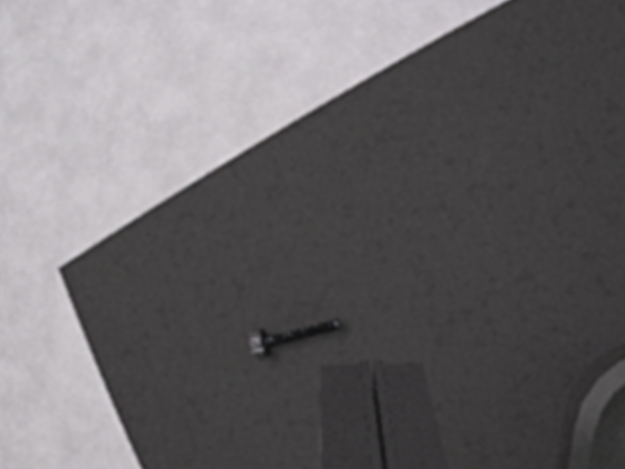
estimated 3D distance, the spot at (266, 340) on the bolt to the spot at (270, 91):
83 centimetres
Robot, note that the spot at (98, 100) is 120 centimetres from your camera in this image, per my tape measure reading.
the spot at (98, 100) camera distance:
120 centimetres
